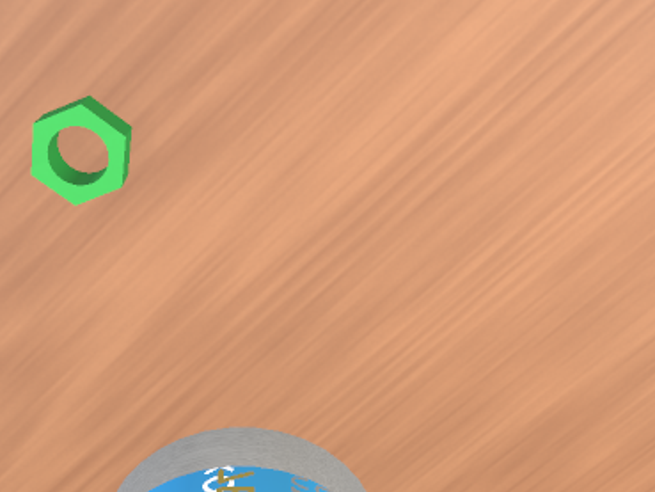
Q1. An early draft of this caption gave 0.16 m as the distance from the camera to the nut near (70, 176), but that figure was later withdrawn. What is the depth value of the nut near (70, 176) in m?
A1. 0.164 m

